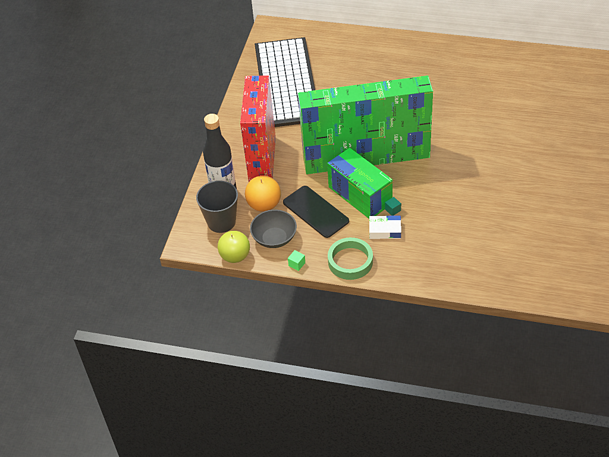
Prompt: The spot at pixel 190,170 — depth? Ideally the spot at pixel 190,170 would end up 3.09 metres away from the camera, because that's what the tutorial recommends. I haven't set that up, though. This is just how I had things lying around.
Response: Roughly 3.46 metres.

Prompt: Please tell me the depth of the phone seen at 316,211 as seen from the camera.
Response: 2.36 metres.

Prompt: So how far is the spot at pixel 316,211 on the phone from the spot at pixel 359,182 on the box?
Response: I get 0.12 metres.

